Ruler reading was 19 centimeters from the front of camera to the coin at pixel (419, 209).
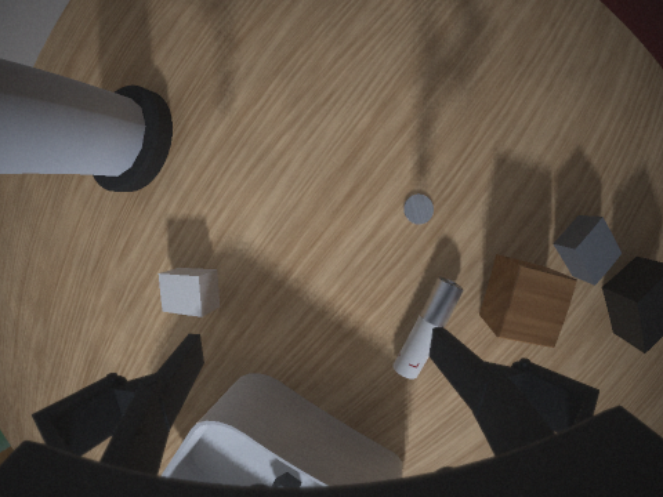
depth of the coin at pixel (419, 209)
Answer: The depth is 19 centimeters.
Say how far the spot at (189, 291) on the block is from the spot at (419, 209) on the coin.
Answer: 16 centimeters
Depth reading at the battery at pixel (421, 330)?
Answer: The depth is 18 centimeters.
